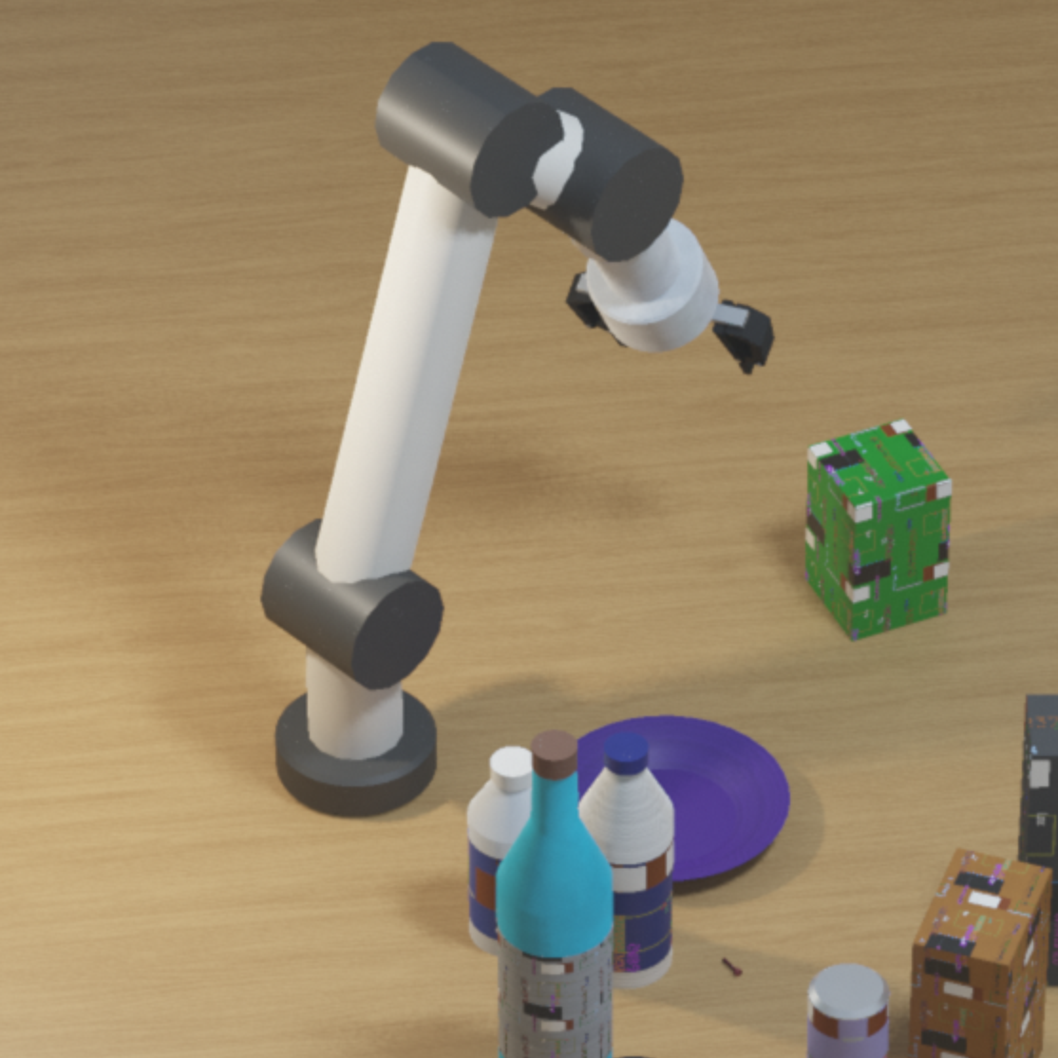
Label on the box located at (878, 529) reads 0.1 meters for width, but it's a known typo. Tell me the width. That'd be about 0.11 meters.
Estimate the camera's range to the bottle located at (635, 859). Its depth is about 5.18 meters.
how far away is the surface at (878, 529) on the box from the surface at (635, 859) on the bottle It comes to 0.41 meters.
